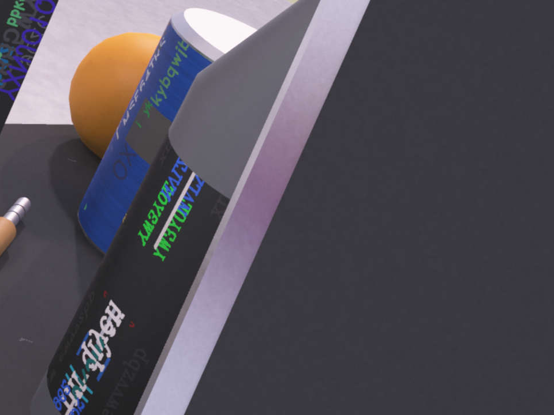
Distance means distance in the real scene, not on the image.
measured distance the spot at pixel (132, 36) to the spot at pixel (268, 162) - 0.307 metres
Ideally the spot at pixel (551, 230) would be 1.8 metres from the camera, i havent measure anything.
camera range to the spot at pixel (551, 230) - 0.242 metres
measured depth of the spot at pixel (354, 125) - 0.229 metres
